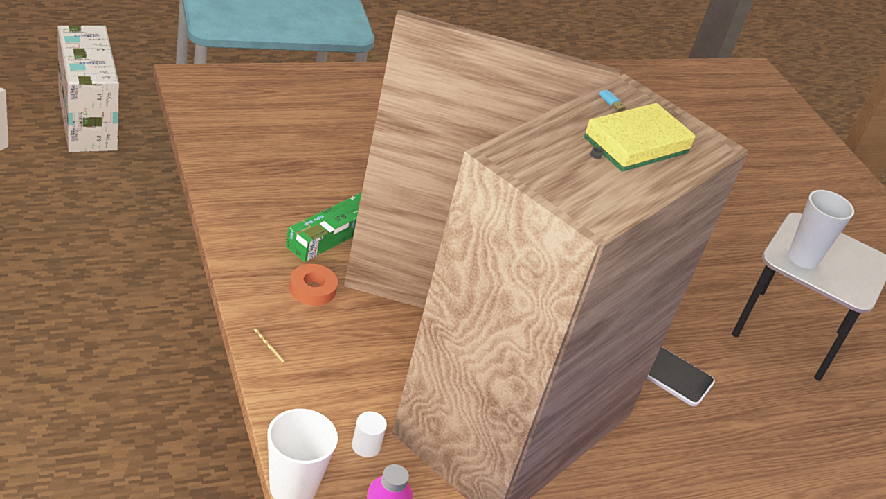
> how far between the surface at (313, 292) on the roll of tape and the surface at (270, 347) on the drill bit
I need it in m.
0.12 m
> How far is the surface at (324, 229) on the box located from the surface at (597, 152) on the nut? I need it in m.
0.6 m
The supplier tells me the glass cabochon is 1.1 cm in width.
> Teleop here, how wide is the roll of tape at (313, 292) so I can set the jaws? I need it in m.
0.07 m
